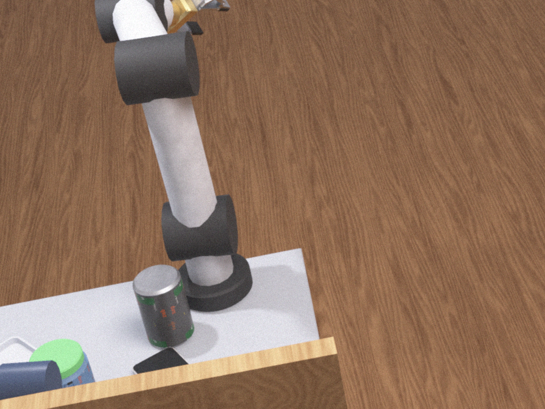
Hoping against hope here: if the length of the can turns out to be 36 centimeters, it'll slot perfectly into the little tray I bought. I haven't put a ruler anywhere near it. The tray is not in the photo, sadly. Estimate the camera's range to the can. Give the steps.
Physical span ~ 12.7 cm
Endpoints: (152, 266), (175, 346)
Span in the image = sqrt((175 - 152)**2 + (346 - 266)**2) = 83 px
Focal length ~ 1210 px
Depth = focal length * physical span / span in the image = 1210 * 12.7 / 83 = 185.1 cm
